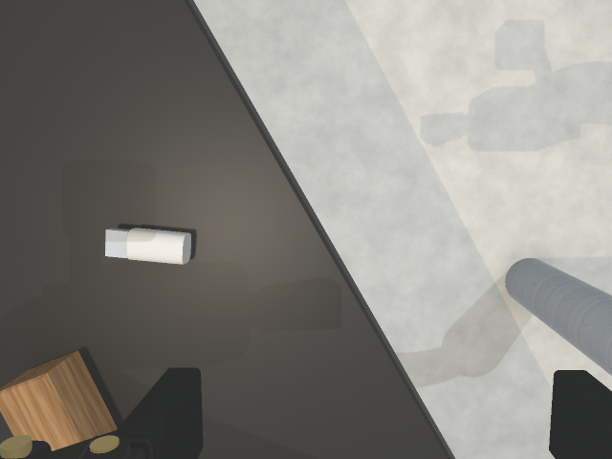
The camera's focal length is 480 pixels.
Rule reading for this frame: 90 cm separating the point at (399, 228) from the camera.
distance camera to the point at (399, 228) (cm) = 90
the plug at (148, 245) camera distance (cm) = 27.4
